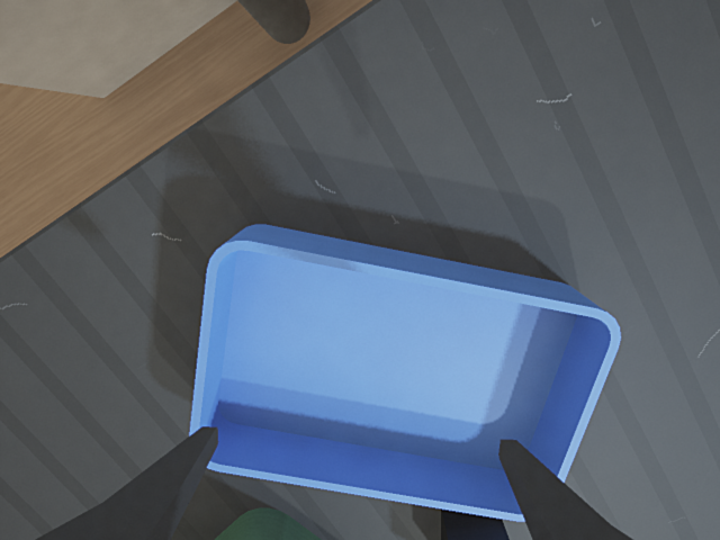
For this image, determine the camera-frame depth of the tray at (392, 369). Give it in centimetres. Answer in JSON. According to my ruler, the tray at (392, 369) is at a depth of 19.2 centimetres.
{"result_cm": 19.2}

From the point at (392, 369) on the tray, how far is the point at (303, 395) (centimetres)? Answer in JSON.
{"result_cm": 4.1}

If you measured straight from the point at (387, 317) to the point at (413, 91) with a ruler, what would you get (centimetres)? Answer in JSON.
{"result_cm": 8.8}

